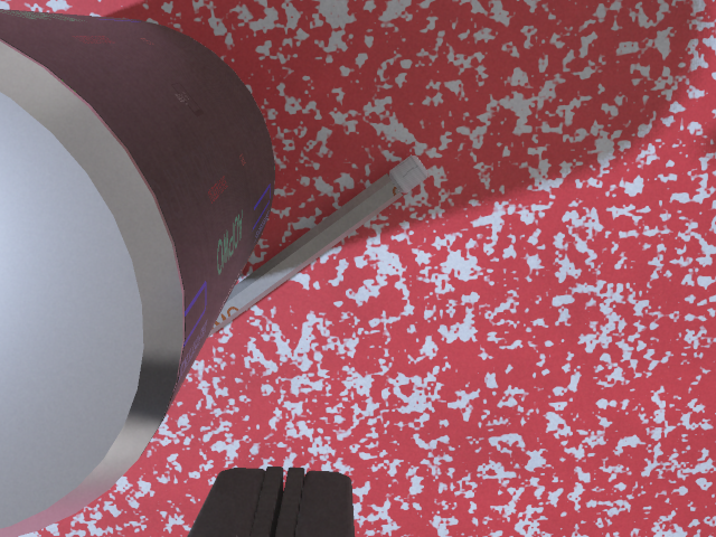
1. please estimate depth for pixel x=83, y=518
Pixel x=83, y=518 sits about 23.1 cm away.
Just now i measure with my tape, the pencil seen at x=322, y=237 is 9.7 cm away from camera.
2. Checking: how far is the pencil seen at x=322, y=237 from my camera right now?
9.7 cm, as you mentioned.
